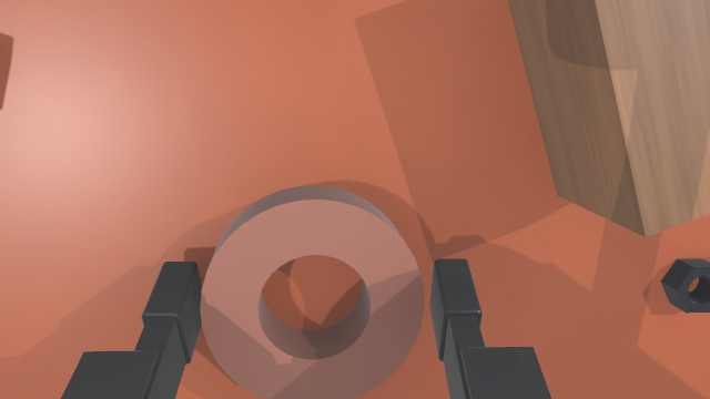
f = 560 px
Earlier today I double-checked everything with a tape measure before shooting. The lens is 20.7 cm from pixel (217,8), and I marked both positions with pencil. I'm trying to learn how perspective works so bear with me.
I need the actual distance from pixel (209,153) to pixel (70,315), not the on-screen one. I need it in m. Straight line: 0.087 m.
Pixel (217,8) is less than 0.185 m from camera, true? no
